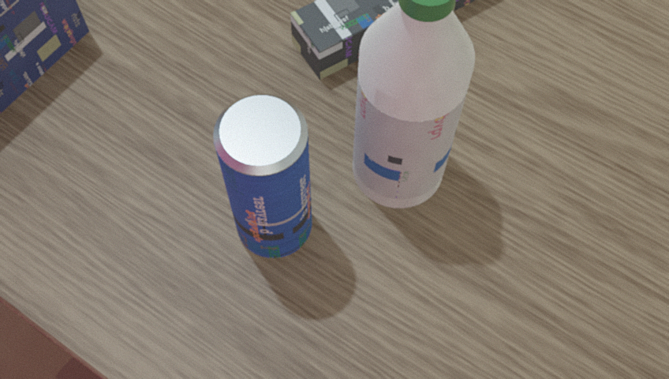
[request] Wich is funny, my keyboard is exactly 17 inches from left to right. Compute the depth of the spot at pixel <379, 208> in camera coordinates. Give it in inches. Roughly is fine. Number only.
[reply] 22
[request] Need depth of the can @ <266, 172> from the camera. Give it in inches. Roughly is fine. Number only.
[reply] 17
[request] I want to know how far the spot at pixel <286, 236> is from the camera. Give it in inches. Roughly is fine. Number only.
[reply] 20
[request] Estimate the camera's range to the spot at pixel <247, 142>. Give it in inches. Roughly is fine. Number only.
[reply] 17
